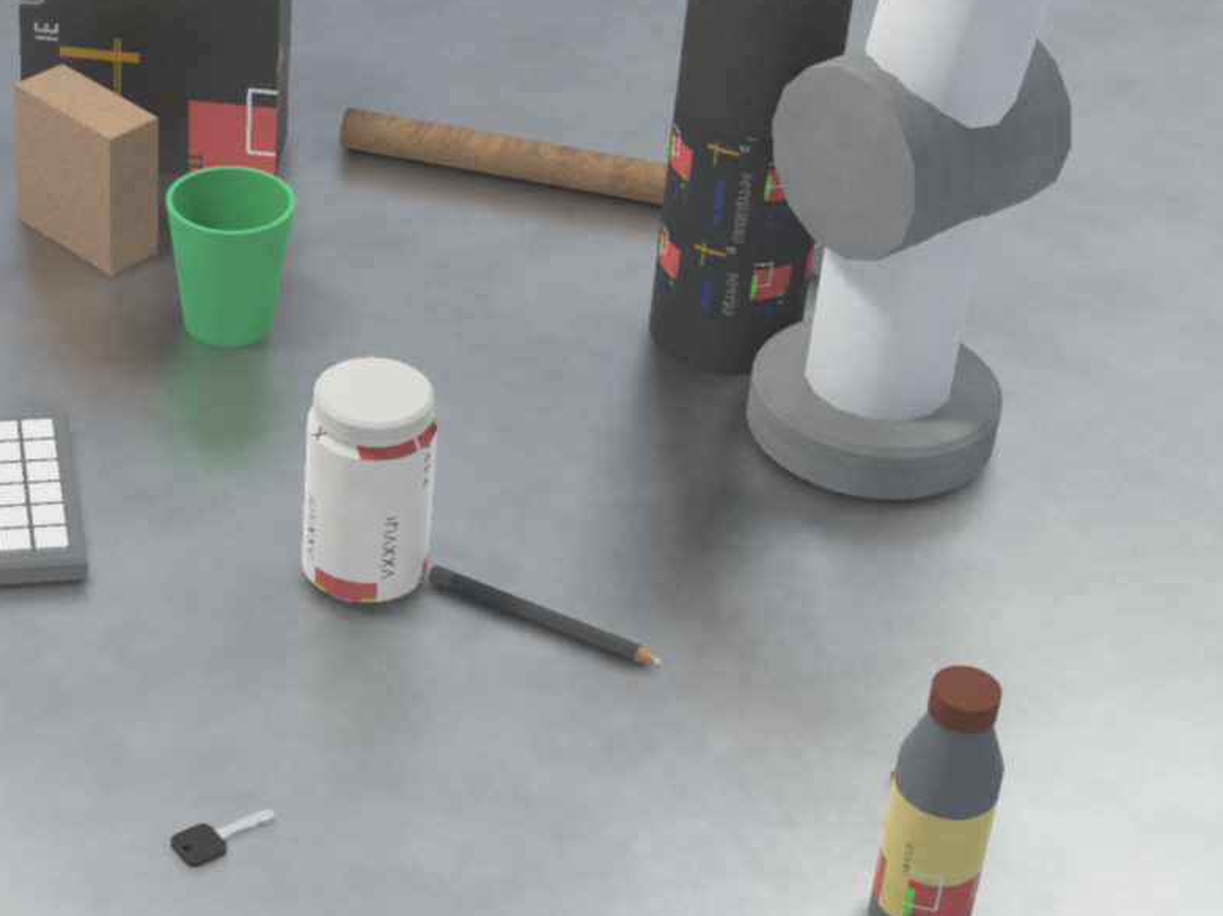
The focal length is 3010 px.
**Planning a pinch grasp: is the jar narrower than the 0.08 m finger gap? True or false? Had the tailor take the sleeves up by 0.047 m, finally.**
true

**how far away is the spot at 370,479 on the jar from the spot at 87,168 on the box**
0.36 m

